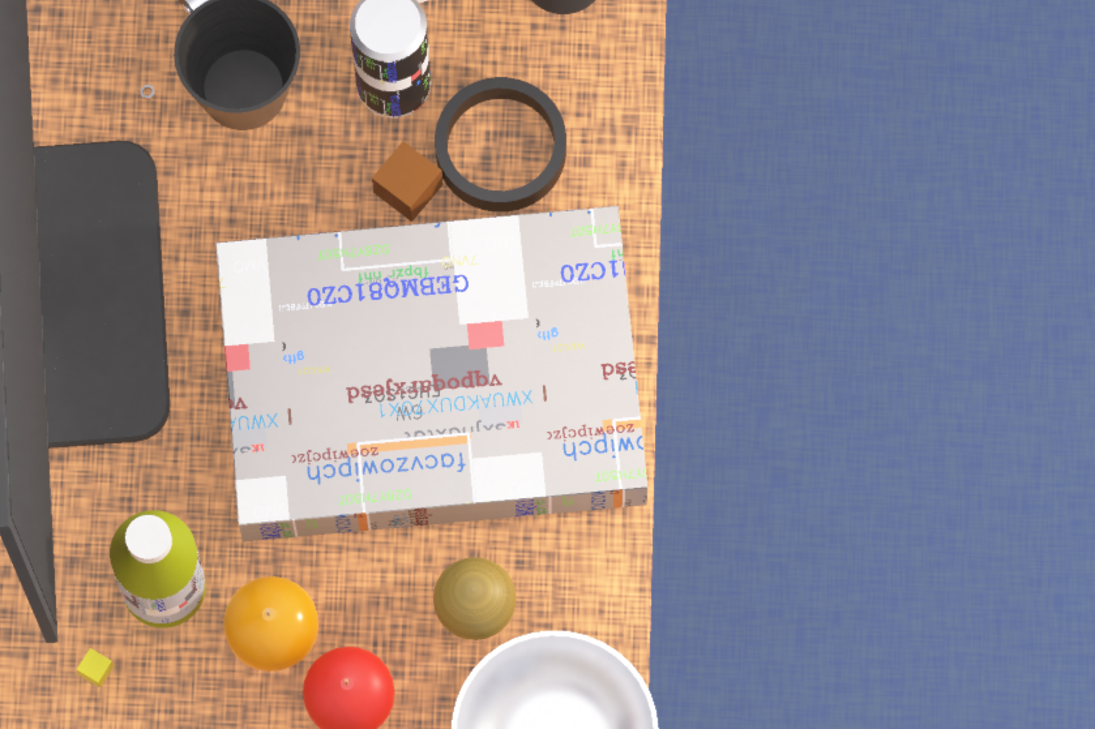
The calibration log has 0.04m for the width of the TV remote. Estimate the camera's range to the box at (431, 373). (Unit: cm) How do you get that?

Actual size: about 28.0 cm
Edge pixels: (229, 391), (633, 355)
Size in pixels = sqrt((633 - 229)^2 + (391 - 355)^2) = 406 px
Focal length: about 5320 px
Depth = focal length * actual size / size in pixels = 5320 * 28.0 / 406 = 366.9 cm
